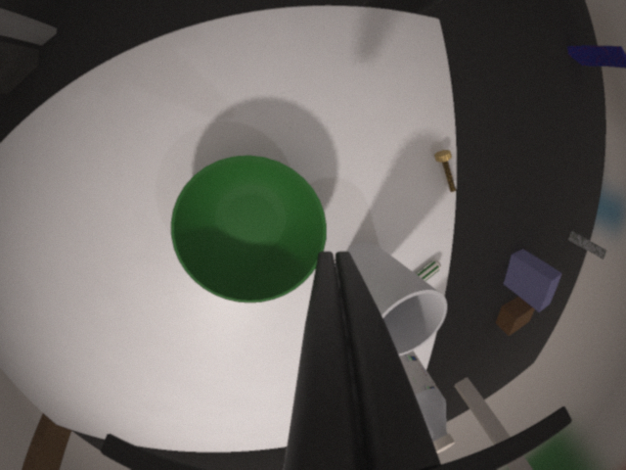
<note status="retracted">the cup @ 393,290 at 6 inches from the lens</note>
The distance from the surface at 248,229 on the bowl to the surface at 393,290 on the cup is 6 inches.
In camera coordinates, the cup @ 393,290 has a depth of 7 inches.
